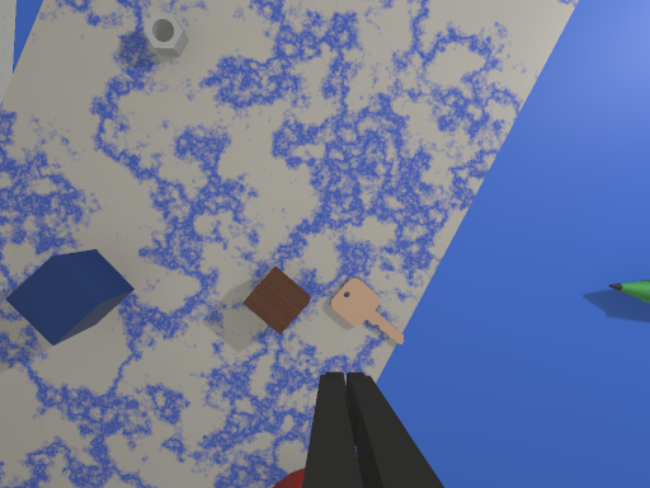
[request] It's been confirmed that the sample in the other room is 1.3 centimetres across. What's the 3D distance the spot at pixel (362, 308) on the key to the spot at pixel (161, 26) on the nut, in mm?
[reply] 209 millimetres
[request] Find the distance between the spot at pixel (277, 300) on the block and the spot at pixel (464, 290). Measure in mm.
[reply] 123 millimetres
